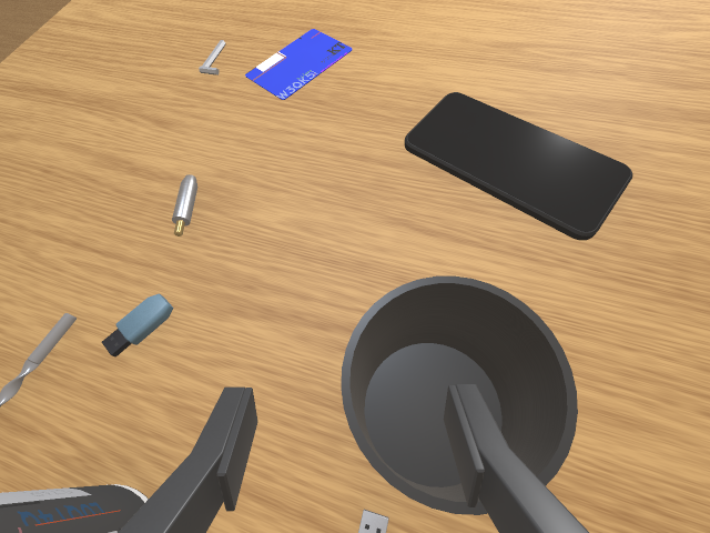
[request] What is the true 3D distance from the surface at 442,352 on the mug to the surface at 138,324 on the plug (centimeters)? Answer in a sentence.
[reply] Measured point to point, the surface at 442,352 on the mug and the surface at 138,324 on the plug are 17.6 cm apart.
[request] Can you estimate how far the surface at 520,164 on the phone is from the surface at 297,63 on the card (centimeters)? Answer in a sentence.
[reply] The 3D distance between the surface at 297,63 on the card and the surface at 520,164 on the phone comes to 21.5 cm.
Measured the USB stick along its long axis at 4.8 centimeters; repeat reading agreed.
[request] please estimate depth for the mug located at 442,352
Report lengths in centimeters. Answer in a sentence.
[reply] Relative to the camera, the mug located at 442,352 sits at a depth of 20.4 cm.
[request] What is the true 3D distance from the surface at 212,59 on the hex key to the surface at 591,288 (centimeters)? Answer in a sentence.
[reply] The distance from the surface at 212,59 on the hex key to the surface at 591,288 is 36 cm.
